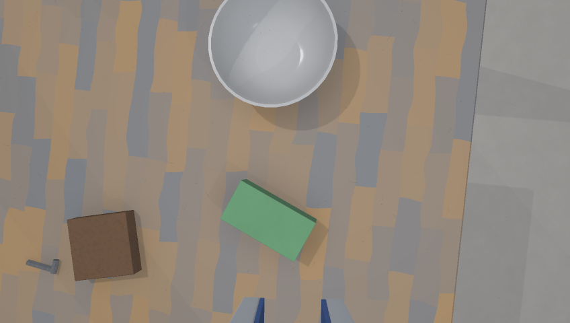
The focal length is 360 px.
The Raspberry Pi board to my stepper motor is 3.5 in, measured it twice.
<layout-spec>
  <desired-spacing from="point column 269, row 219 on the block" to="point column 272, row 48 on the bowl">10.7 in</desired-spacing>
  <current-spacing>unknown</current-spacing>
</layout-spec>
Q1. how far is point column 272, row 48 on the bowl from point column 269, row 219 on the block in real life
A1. Estimated: 7.7 in.

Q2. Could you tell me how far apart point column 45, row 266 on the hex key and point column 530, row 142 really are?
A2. My estimate is 56.7 in.

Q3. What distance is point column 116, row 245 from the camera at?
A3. 16.7 in from the camera.

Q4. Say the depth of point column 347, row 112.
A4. 16.3 in.

